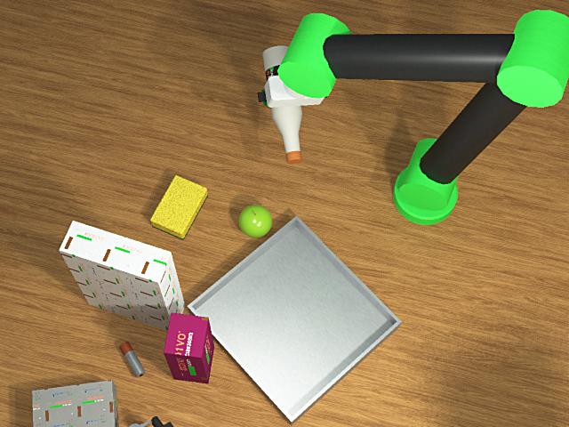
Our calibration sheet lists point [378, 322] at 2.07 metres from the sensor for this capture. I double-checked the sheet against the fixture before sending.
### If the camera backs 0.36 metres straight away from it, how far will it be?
2.43 metres

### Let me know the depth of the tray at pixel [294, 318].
about 2.07 metres

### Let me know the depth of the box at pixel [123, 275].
about 1.79 metres

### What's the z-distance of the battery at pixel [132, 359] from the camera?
about 2.01 metres

